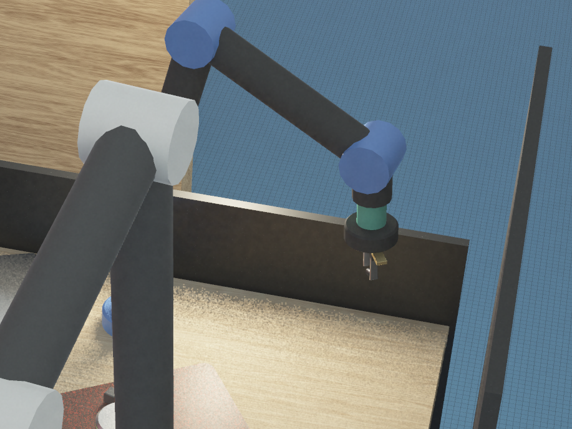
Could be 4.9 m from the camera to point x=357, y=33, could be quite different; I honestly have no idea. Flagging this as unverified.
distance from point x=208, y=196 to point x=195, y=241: 0.1 m
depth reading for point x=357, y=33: 5.4 m
